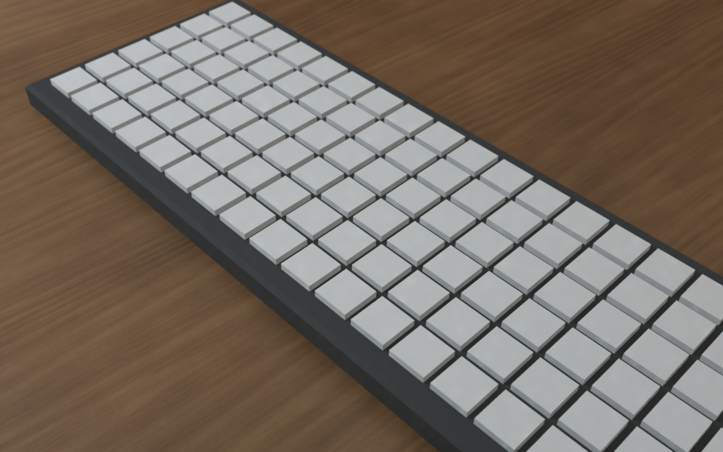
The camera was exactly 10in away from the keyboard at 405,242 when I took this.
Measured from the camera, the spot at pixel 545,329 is 9in away.
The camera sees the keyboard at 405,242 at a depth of 10in.
